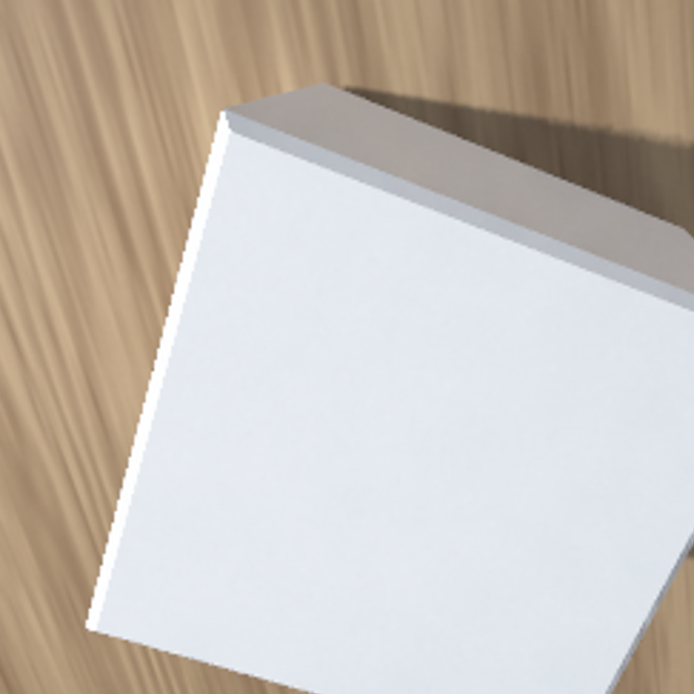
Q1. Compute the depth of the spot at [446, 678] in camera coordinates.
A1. Approx. 8.2 cm.

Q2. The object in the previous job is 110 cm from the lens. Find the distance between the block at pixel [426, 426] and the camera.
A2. Approx. 7.4 cm.

